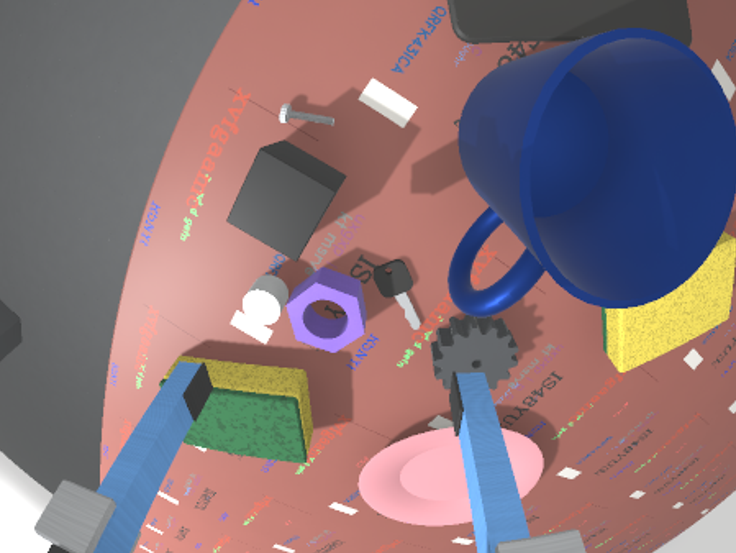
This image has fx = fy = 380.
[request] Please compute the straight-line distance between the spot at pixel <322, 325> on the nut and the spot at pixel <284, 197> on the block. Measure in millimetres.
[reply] Roughly 86 mm.
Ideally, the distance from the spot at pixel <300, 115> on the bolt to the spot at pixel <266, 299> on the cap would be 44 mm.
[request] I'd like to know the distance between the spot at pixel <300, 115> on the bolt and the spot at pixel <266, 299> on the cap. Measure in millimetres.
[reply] About 96 mm apart.
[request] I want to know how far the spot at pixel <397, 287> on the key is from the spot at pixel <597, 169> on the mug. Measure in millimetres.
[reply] Straight line: 128 mm.
